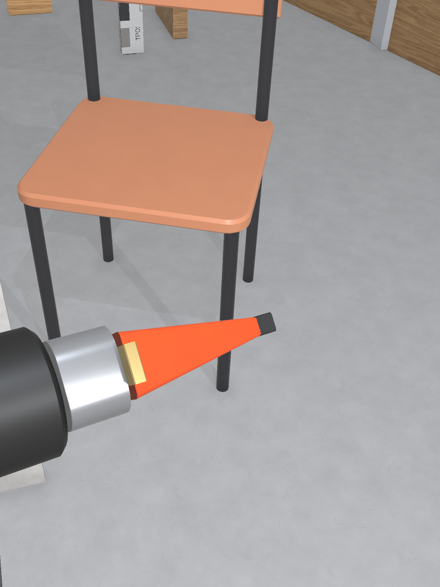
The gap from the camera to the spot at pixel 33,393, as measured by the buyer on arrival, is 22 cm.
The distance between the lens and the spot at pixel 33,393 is 22 cm.
